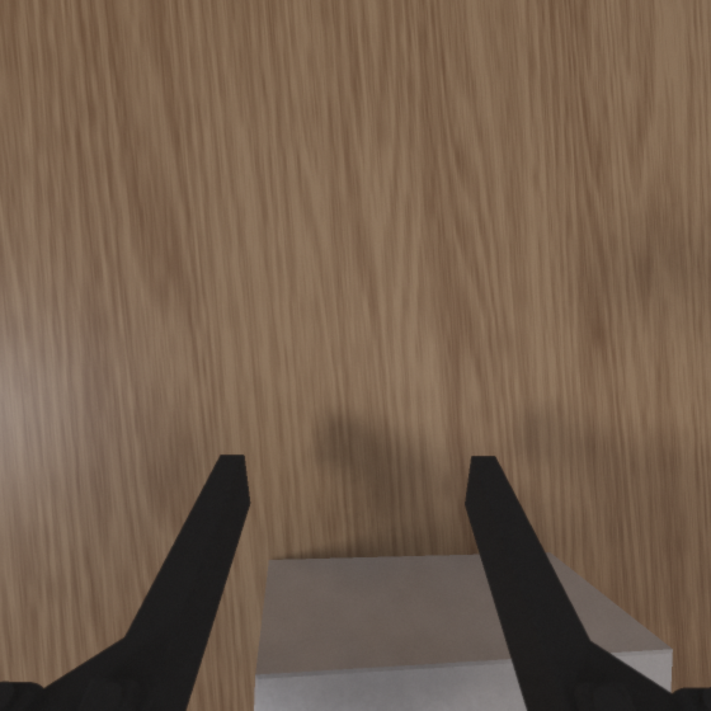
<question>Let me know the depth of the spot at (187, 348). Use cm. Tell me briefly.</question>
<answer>Approximately 14.9 centimeters.</answer>
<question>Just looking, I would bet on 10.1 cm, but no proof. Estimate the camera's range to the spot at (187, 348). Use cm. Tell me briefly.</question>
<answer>It's about 14.9 centimeters away.</answer>
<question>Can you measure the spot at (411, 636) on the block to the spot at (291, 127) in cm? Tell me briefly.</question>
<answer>Approximately 16.1 centimeters.</answer>
